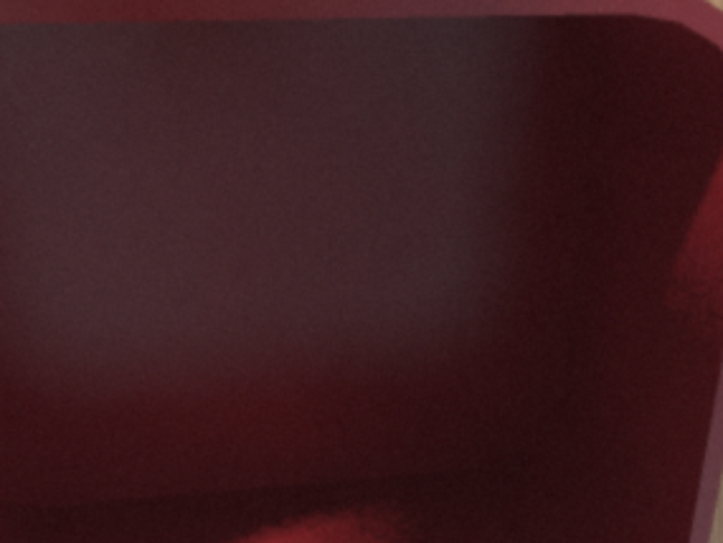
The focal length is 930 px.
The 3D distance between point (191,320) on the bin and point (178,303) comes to 0.6 centimeters.
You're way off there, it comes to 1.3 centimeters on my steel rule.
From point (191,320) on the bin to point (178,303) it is 1.3 centimeters.
